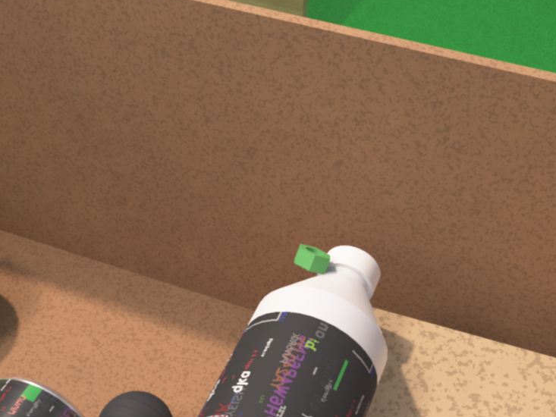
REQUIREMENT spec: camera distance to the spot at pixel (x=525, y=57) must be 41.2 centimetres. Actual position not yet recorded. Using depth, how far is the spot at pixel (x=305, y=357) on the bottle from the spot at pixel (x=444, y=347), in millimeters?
118 mm
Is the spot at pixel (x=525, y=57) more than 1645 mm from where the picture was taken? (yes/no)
yes
